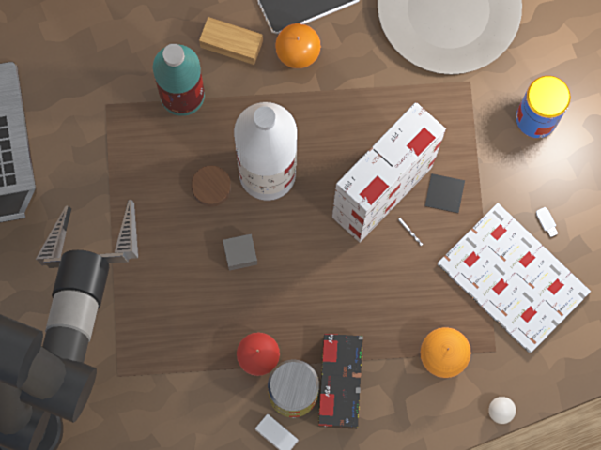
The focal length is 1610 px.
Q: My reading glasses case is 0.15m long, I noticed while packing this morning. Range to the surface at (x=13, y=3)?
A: About 2.5m
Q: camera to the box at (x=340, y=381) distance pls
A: About 2.4m
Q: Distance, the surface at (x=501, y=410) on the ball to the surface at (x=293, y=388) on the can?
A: About 0.3m
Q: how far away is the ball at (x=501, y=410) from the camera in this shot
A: About 2.4m
